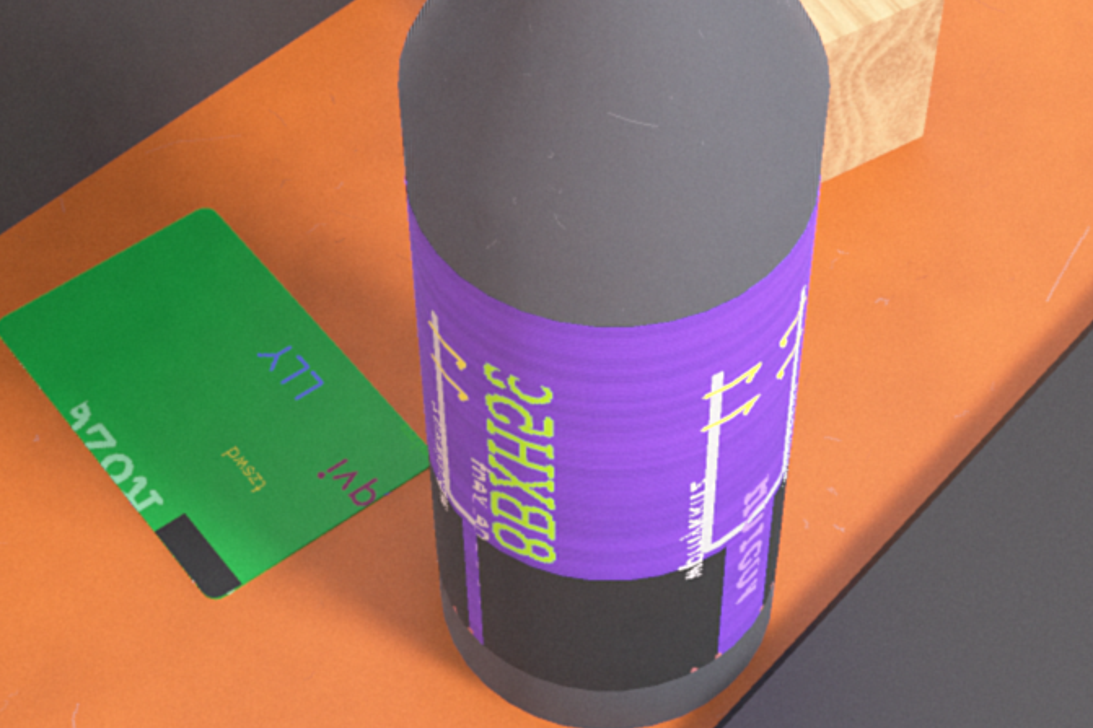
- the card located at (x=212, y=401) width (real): 2.1 inches
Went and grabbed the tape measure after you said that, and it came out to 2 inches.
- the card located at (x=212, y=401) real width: 2 inches
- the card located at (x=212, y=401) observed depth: 18.6 inches
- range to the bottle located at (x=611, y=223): 12.8 inches
